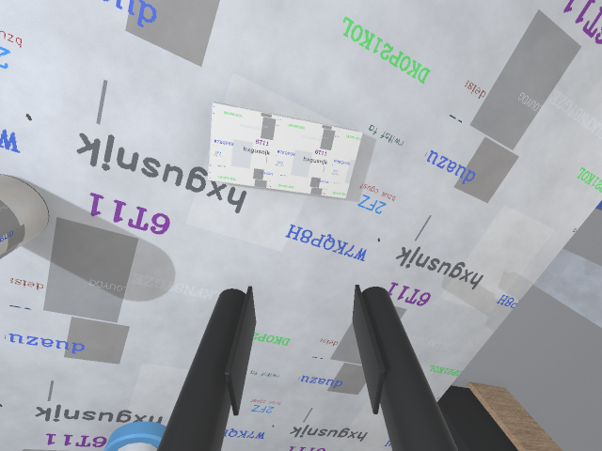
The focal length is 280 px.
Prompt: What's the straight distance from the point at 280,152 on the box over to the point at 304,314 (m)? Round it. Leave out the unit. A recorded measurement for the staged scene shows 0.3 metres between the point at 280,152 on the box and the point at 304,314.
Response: 0.3

